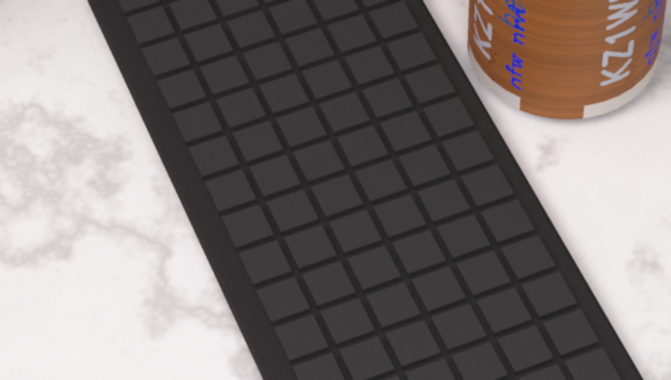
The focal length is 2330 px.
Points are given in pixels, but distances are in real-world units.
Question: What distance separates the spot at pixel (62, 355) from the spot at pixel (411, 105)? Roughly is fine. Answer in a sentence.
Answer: As the crow flies, the spot at pixel (62, 355) to the spot at pixel (411, 105) is 18 centimetres.

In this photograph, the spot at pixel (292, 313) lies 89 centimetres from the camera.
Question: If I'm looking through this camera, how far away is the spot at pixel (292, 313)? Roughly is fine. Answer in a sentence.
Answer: Along the camera's viewing axis, the spot at pixel (292, 313) is 89 centimetres out.

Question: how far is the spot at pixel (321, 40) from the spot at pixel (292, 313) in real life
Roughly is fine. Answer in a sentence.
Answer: From the spot at pixel (292, 313) to the spot at pixel (321, 40) it is 14 centimetres.

